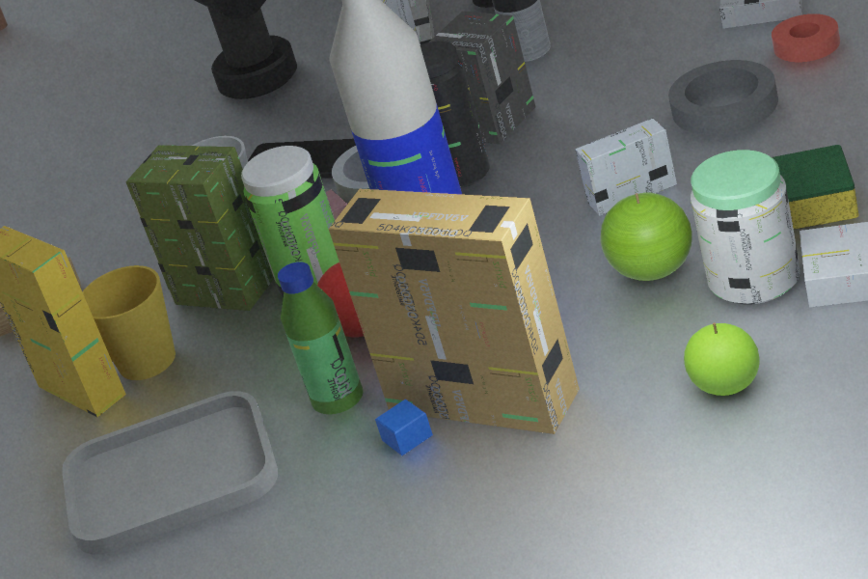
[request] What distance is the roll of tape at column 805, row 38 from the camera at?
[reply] 1.9m.
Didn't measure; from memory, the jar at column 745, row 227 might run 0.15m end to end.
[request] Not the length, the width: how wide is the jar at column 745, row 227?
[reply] 0.08m.
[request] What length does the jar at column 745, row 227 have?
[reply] 0.14m.
